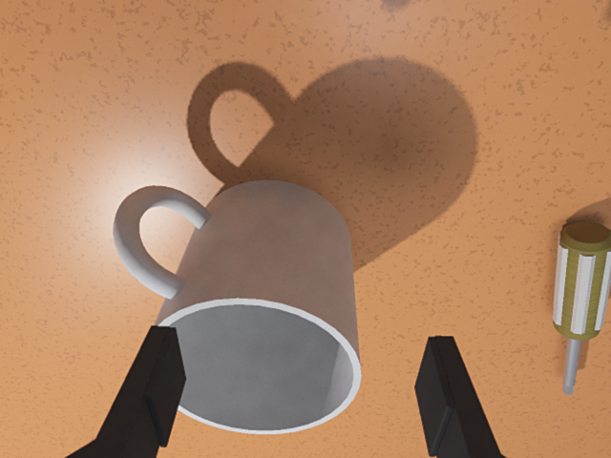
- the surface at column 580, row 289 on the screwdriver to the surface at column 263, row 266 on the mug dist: 0.172 m
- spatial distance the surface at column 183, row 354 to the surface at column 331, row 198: 0.108 m
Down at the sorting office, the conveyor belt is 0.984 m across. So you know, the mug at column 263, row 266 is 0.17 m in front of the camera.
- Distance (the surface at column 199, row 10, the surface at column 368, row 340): 0.218 m
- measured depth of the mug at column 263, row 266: 0.17 m
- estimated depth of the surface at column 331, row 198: 0.23 m
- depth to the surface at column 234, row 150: 0.216 m
